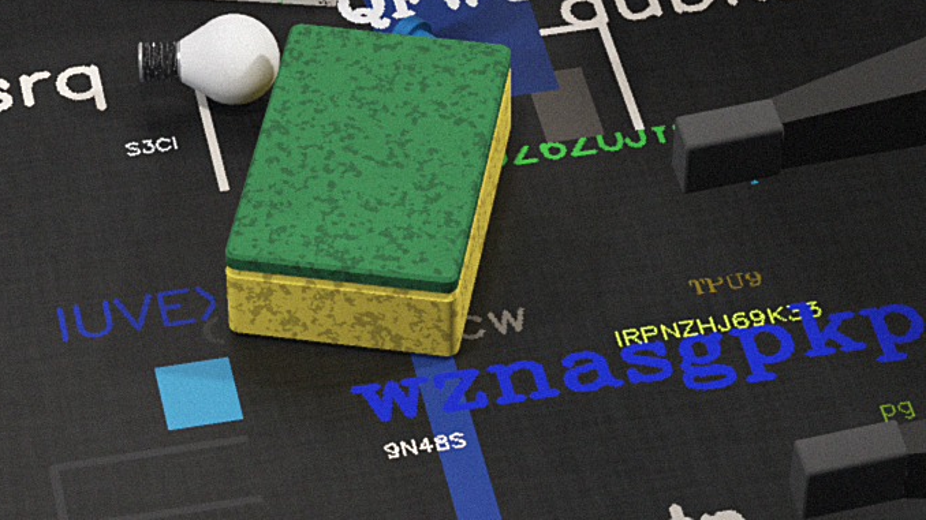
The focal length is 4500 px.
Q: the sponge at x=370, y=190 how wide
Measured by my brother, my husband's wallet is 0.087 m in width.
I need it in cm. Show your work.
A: Depth ≈ 123.7 cm
Opposite edges: (251, 160), (489, 216)
Size in pixels = √((489 - 251)² + (216 - 160)²) = 244 px
Physical size = depth × size in pixels / focal length = 123.7 × 244 / 4500 = 6.7 cm
